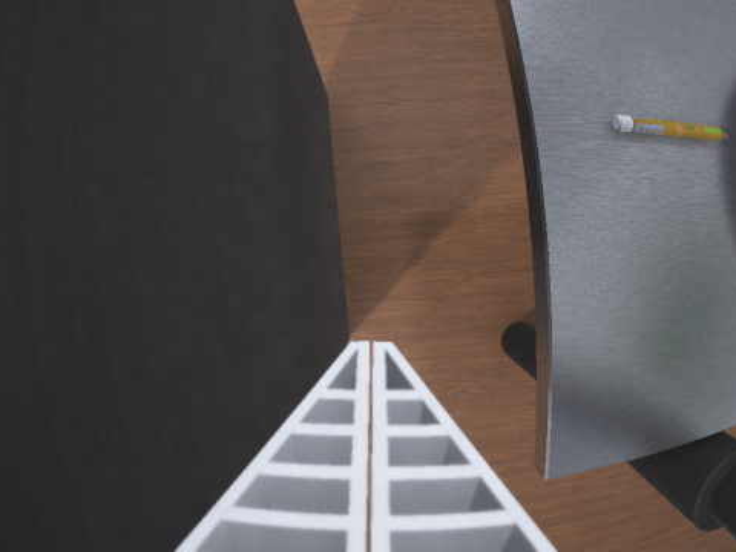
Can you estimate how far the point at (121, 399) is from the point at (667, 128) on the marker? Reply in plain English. 358 mm
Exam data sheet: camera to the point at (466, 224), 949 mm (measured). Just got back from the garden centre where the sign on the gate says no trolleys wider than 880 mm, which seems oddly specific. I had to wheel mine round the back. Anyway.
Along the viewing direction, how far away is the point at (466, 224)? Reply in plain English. The camera is 949 mm from the point at (466, 224).
